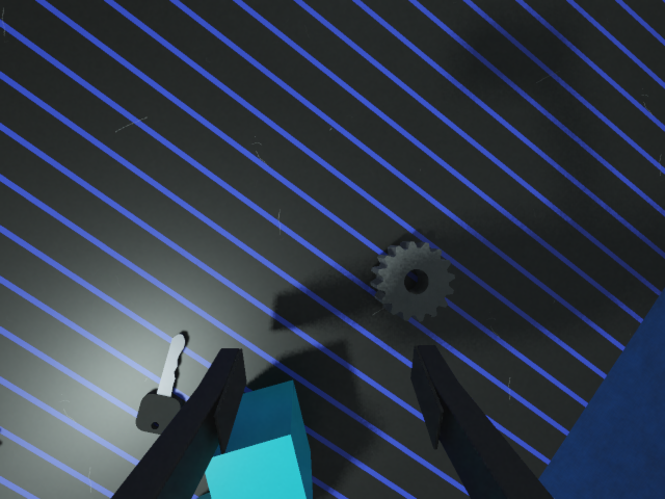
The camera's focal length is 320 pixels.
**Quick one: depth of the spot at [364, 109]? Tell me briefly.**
About 176 mm from the camera.

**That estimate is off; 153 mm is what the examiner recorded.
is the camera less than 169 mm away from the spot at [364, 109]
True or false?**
true

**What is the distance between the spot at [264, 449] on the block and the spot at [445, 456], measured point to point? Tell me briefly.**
103 mm

